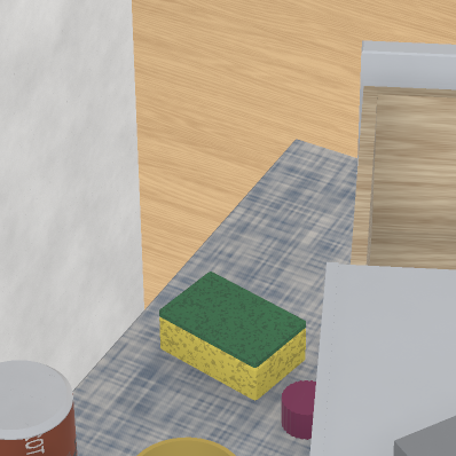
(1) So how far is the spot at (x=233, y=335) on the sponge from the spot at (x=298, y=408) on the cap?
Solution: About 0.08 m
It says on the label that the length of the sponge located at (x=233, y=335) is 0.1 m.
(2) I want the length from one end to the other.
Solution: 0.1 m
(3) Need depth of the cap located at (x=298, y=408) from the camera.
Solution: About 1.59 m
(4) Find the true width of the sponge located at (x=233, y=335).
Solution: About 0.07 m
